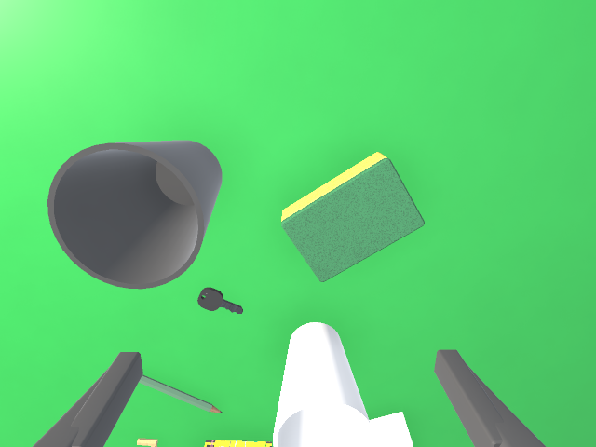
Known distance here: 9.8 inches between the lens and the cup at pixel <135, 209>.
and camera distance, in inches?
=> 9.8
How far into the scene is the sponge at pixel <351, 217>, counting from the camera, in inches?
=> 10.4
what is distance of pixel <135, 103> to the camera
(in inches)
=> 10.6
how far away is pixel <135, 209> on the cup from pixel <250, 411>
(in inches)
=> 9.5
